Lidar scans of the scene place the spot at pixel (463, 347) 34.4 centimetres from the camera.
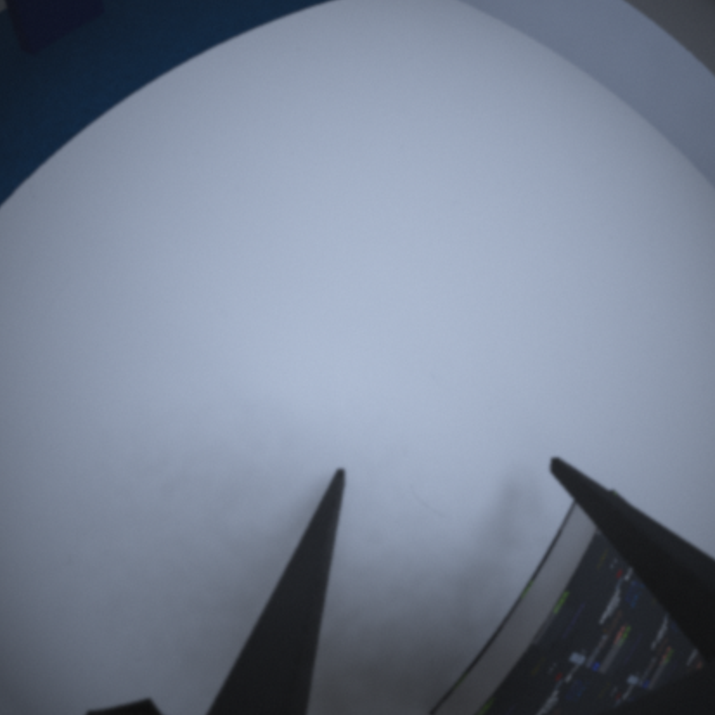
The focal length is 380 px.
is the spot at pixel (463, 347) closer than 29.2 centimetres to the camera Nope
